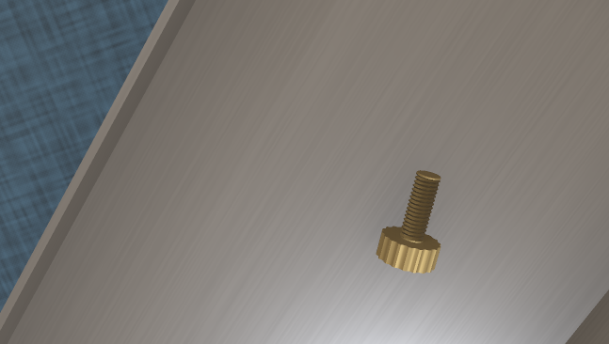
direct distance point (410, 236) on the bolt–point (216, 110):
73 mm.
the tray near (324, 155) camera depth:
225 mm.
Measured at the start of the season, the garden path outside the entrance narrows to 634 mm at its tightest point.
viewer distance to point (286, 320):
241 mm.
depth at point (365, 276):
237 mm.
